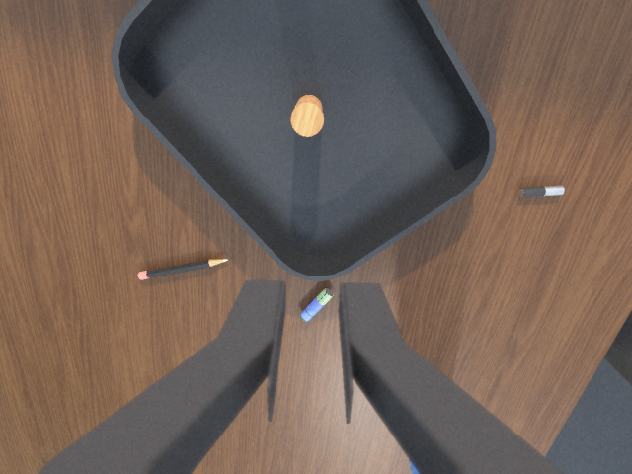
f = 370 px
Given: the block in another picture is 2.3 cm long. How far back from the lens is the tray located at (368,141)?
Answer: ~38.6 cm.
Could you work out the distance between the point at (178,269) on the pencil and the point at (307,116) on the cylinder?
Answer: ~25.5 cm.
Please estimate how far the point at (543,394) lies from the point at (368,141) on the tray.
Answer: ~46.5 cm.
